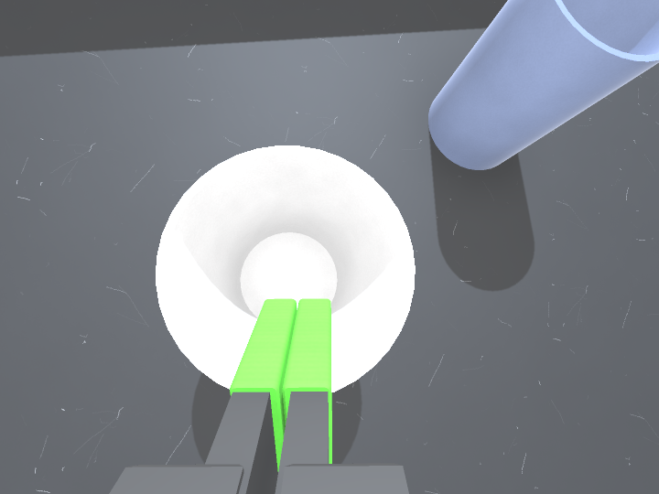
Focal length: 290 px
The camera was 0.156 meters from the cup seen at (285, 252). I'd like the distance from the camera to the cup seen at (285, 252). 0.156 meters
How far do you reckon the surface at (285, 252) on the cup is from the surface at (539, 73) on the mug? 0.135 meters
